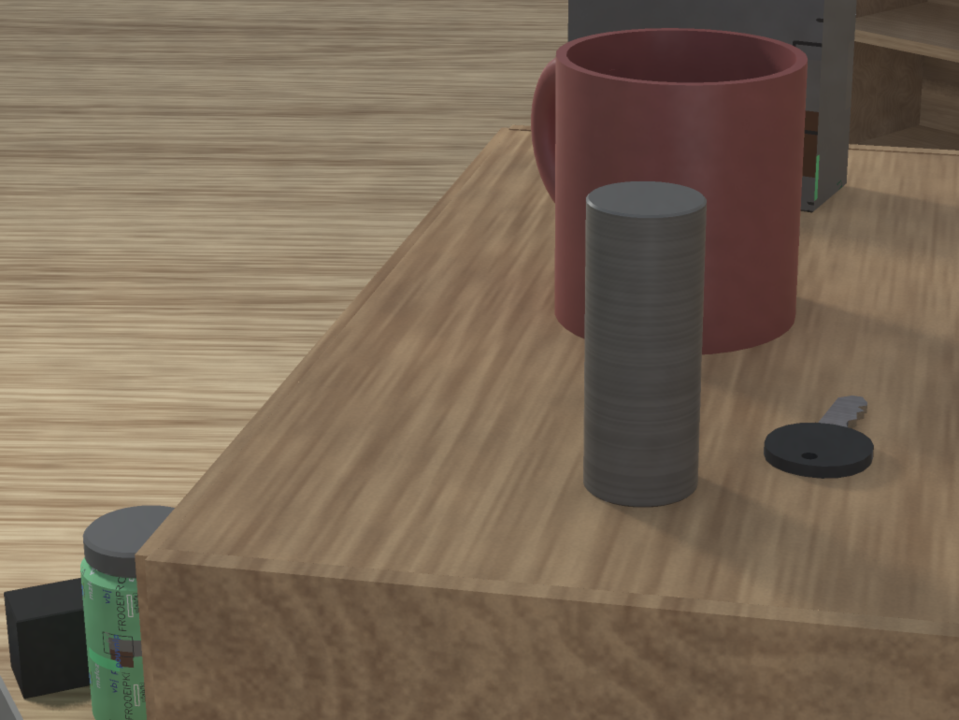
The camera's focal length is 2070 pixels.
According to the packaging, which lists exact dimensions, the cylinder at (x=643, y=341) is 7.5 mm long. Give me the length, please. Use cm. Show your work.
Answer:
7.5 mm can't be right, so I'll go by the picture.
Depth: about 47.7 cm
Opposite edges: (640, 507), (646, 182)
Apparent span = sqrt((646 - 640)^2 + (507 - 182)^2) = 325 px
Actual span = depth * apparent span / focal length = 47.7 * 325 / 2070 = 7.5 cm
